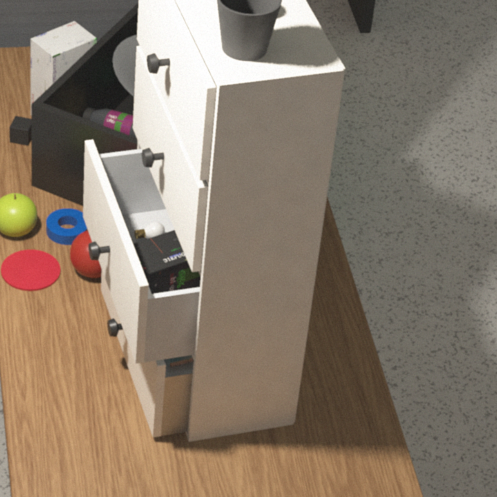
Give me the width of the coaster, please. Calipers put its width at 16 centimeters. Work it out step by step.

Physical span = 16.0 cm (from the question)
Answer: 16.0 cm
